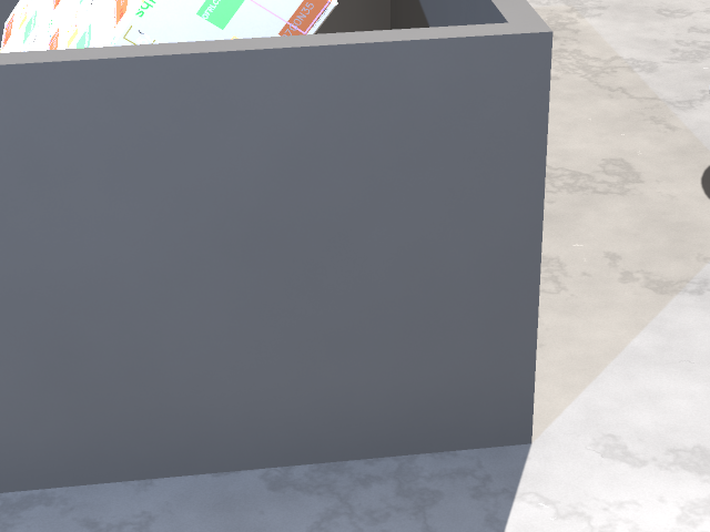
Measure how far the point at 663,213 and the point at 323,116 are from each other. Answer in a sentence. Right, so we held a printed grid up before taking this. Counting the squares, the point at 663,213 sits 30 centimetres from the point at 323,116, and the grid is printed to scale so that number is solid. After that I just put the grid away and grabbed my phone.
The Euclidean distance from the point at 663,213 to the point at 323,116 measures 30 centimetres.
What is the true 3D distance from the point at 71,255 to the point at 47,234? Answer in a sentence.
The 3D distance between the point at 71,255 and the point at 47,234 comes to 1.1 centimetres.
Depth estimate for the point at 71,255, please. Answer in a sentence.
Along the camera's viewing axis, the point at 71,255 is 44.2 centimetres out.
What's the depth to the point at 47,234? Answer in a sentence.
Relative to the camera, the point at 47,234 sits at a depth of 43.8 centimetres.
